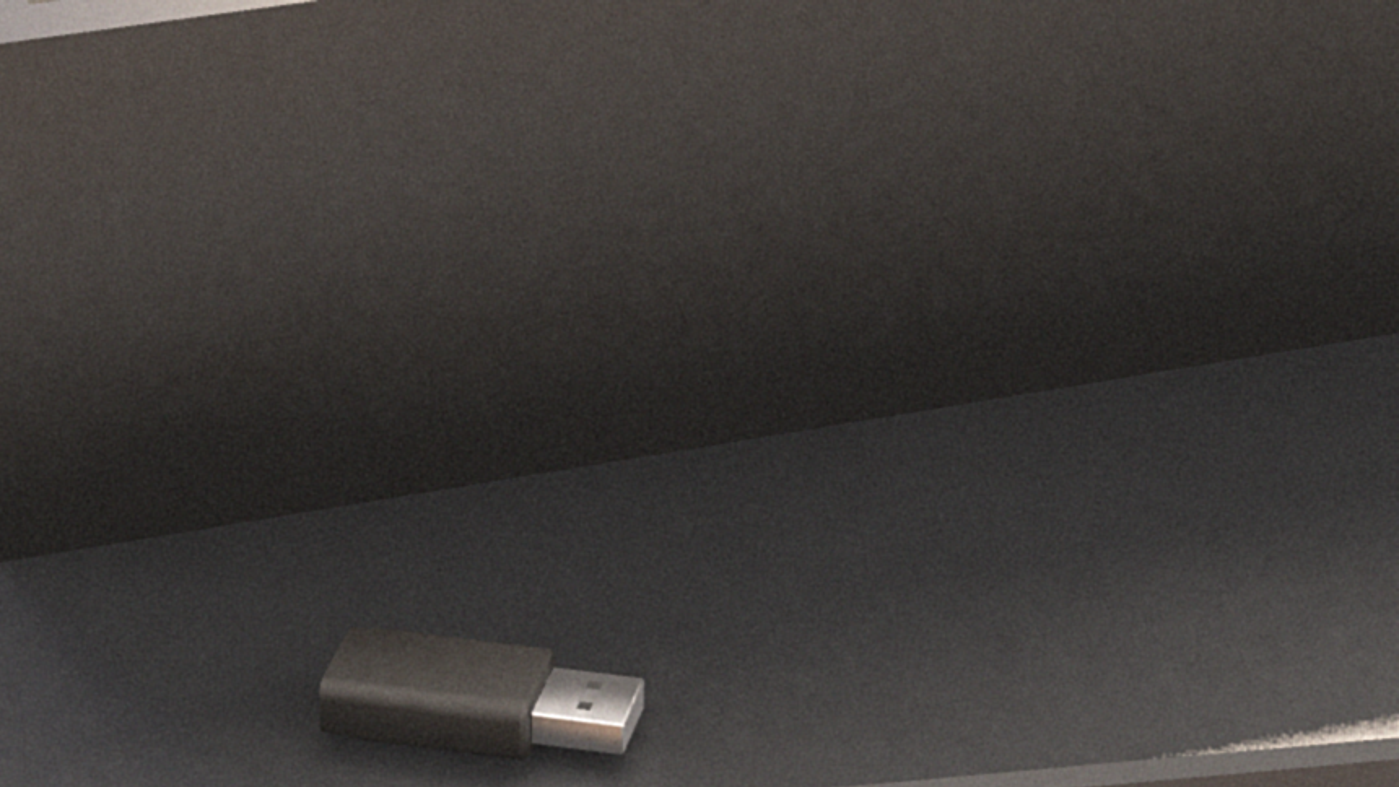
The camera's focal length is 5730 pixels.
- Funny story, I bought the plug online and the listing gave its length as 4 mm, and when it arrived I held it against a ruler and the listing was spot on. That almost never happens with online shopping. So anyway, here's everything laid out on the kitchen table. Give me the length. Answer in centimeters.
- I think there's been a mix-up: it looks like 4 centimeters, not 4 mm.
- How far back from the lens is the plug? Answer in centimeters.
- The plug sits about 71.8 centimeters away.
